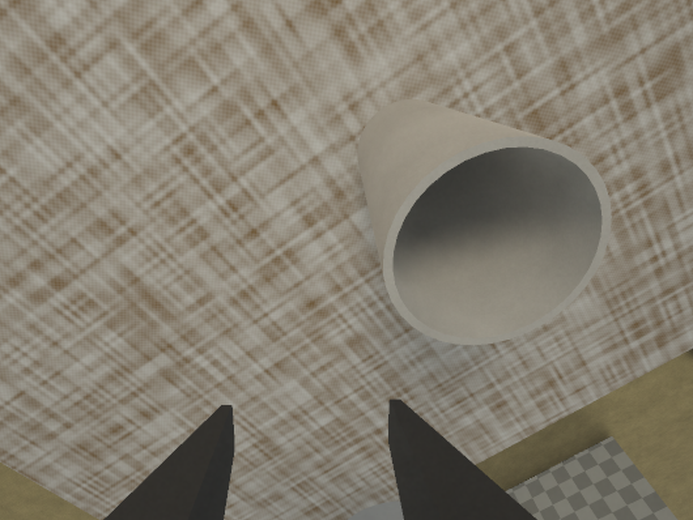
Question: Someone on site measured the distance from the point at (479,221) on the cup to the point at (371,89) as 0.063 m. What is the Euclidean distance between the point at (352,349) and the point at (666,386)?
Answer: 1.239 m

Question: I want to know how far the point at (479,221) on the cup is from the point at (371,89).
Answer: 0.063 m

